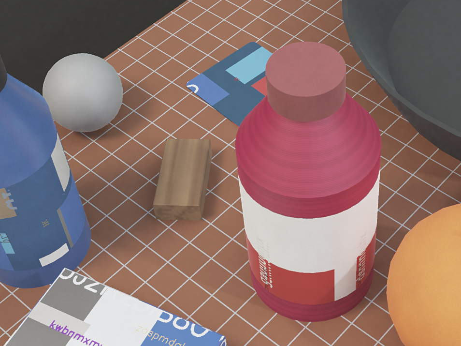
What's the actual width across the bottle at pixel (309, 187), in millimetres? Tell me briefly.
Looks like 57 mm.

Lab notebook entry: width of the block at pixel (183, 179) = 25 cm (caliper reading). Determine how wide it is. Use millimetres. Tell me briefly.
It looks closer to 25 mm, so I'd double-check that 25 cm.

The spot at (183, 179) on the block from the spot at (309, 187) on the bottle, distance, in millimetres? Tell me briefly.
Looks like 128 mm.

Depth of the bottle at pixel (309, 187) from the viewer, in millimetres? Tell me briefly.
Approximately 334 mm.

